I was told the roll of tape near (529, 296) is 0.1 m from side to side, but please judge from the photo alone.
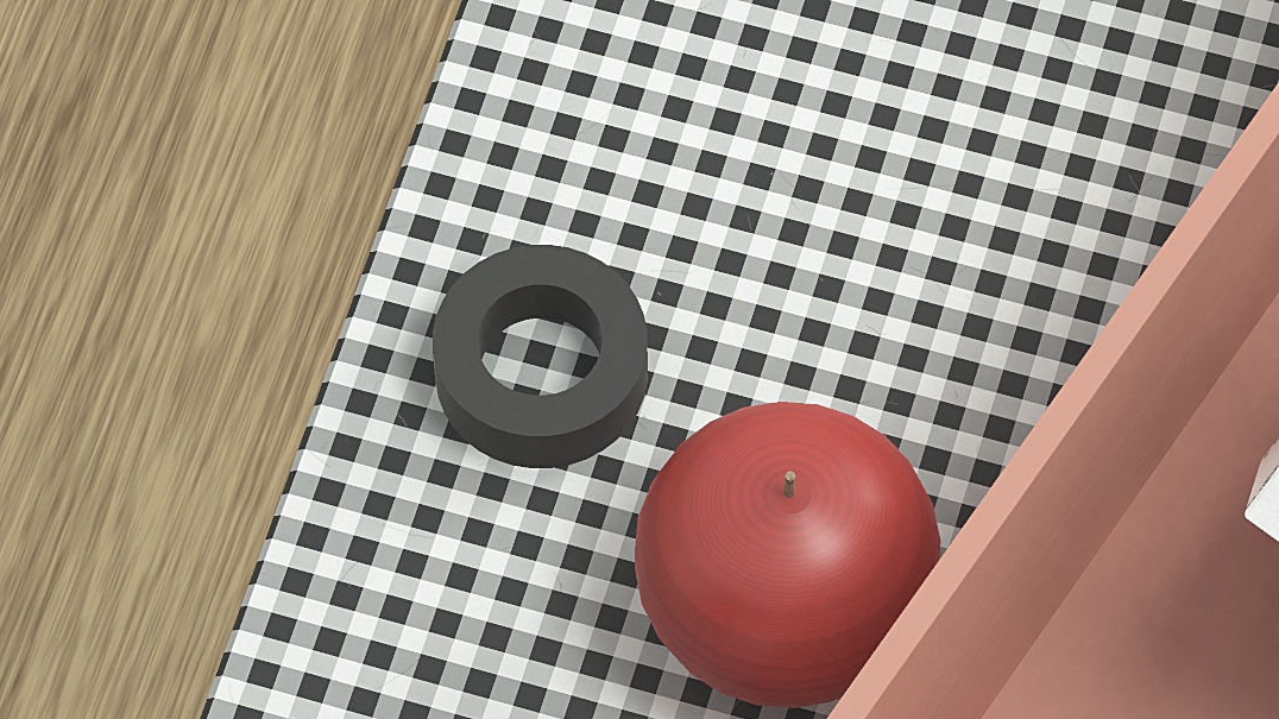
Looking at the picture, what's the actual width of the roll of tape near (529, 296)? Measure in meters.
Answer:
0.05 m
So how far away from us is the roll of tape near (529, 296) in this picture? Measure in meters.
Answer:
1.49 m
